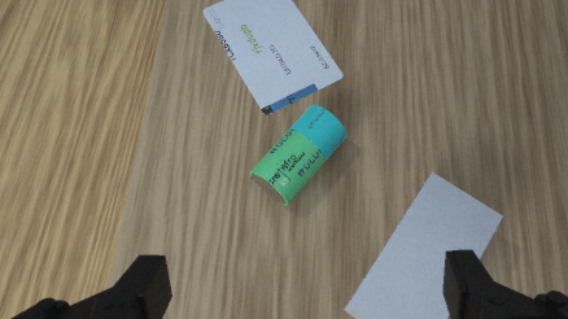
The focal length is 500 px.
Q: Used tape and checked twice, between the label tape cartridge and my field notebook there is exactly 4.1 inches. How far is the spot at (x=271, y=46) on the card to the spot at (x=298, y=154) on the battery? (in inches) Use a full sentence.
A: Measured point to point, the spot at (x=271, y=46) on the card and the spot at (x=298, y=154) on the battery are 3.5 inches apart.
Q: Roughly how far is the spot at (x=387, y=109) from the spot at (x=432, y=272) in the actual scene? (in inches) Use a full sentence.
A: The Euclidean distance from the spot at (x=387, y=109) to the spot at (x=432, y=272) measures 4.1 inches.
